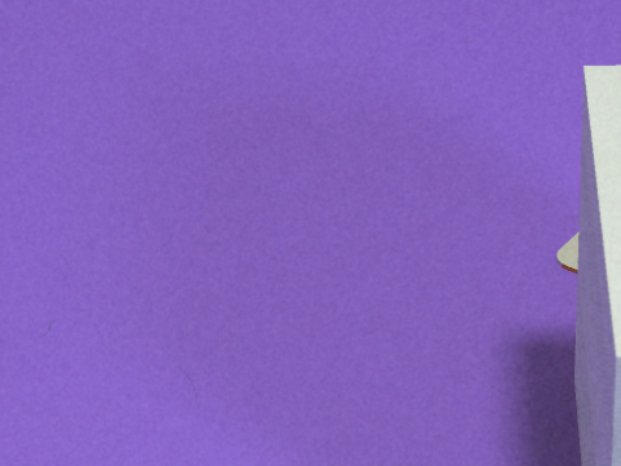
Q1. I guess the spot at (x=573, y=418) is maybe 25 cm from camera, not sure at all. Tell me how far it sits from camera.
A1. Approx. 29.8 cm.

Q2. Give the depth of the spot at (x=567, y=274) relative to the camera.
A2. Approx. 32.6 cm.

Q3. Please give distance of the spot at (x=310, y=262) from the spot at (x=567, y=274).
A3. Approx. 3.8 cm.

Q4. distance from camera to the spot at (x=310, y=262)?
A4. Approx. 33.2 cm.

